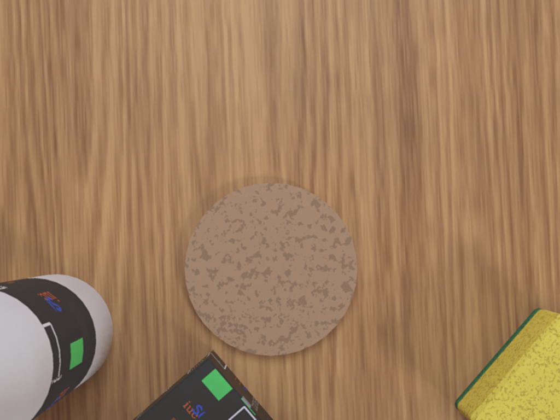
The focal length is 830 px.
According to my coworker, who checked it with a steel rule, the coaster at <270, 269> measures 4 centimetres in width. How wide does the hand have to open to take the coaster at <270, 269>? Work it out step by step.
Physical size ≈ 4.0 cm (as stated)
So the width is 4.0 cm.
